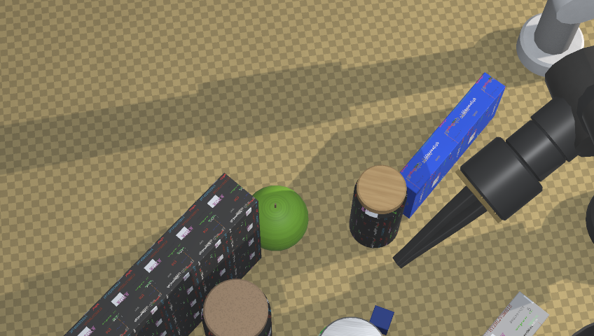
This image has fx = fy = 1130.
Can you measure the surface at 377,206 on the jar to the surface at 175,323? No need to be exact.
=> 1 foot.
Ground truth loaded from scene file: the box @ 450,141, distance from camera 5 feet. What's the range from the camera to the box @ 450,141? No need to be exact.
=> 5 feet.
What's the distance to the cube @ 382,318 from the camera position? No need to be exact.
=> 5 feet.
